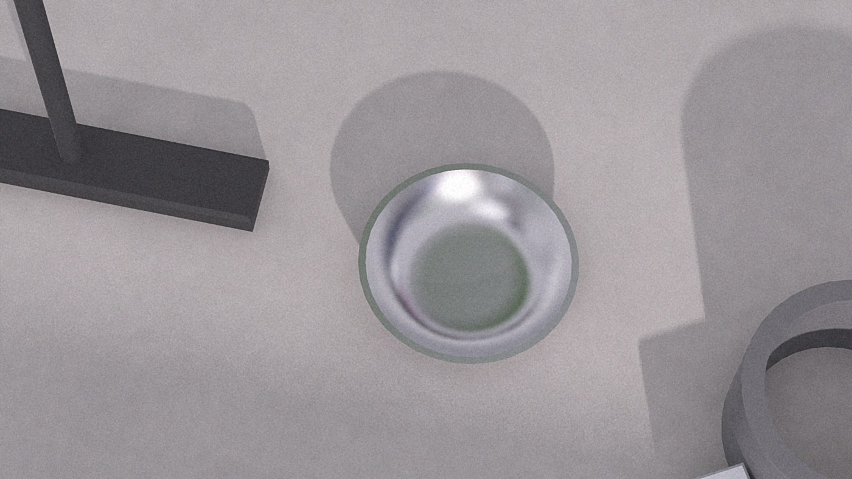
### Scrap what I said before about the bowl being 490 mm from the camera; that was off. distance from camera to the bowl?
822 mm.

